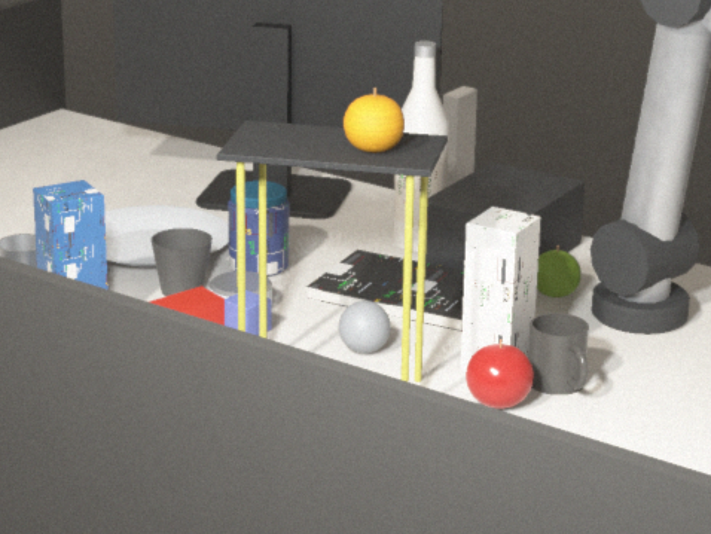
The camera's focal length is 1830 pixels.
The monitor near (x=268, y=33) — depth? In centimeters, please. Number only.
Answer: 274
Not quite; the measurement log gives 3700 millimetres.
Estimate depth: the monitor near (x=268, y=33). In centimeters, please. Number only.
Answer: 370
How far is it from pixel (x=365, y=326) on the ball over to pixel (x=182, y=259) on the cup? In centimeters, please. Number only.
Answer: 41
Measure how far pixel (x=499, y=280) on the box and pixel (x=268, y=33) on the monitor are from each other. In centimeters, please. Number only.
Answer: 96
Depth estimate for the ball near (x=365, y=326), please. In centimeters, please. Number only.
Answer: 310
